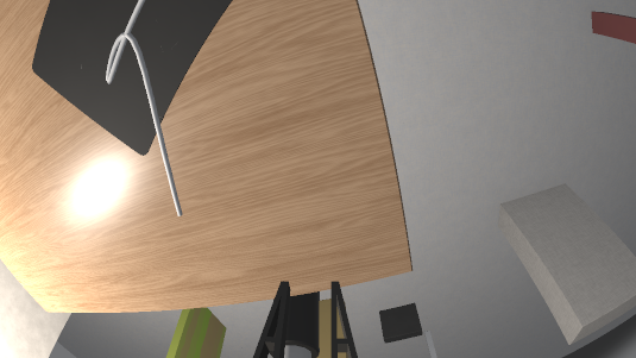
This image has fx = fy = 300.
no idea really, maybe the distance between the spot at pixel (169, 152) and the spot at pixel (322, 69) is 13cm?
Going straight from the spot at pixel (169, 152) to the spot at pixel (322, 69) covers 17.7cm.
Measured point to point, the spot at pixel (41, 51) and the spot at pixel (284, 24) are 29.4cm apart.
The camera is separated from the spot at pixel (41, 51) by 21.3cm.
